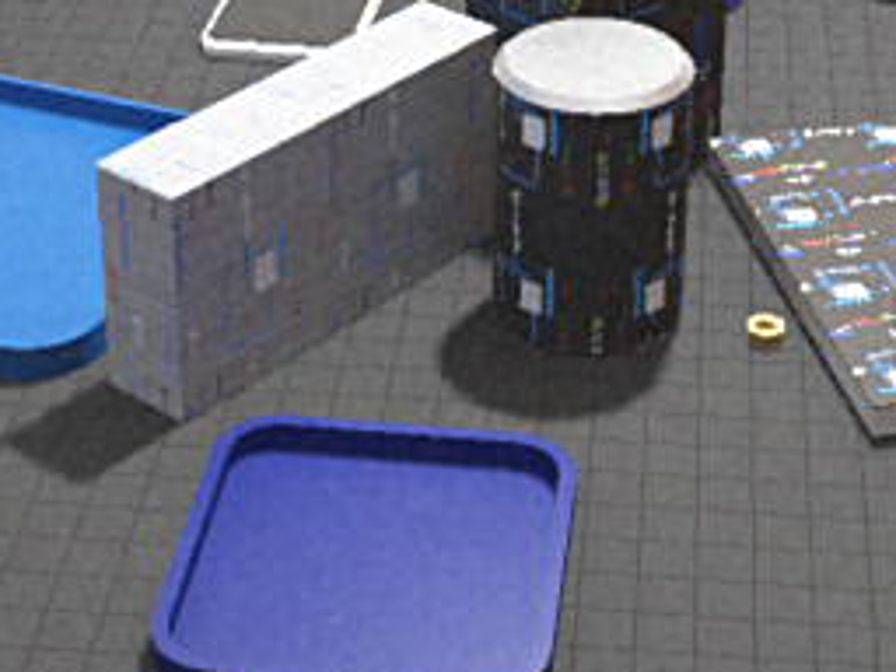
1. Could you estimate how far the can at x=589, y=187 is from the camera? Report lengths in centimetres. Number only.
91.9
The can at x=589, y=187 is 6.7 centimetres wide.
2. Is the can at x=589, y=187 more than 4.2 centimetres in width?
yes
